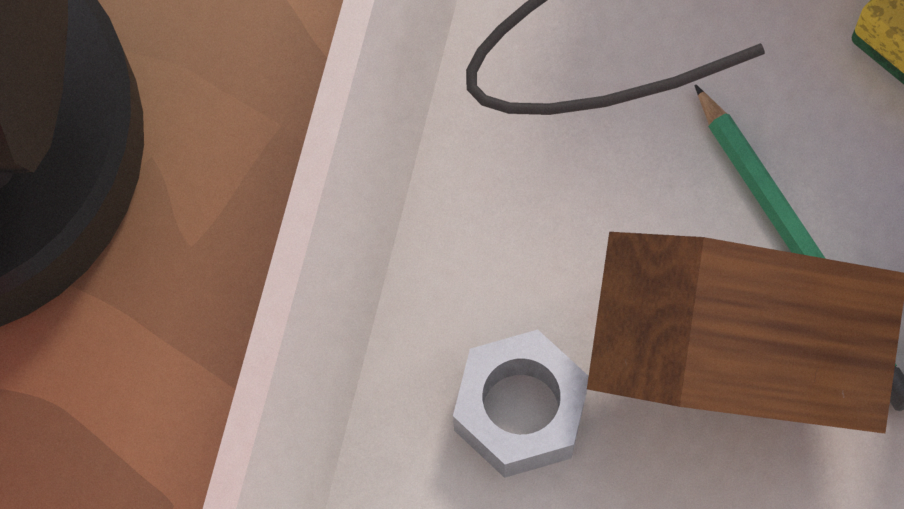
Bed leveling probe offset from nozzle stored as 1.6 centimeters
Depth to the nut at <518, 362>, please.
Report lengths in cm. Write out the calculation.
Physical size ≈ 3.9 cm
Endpoints: (459, 389), (581, 417)
Size in pixels = √((581 - 459)² + (417 - 389)²) = 125 px
Focal length ≈ 2100 px
Depth = focal length · physical size / size in pixels = 2100 · 3.9 / 125 = 65.5 cm
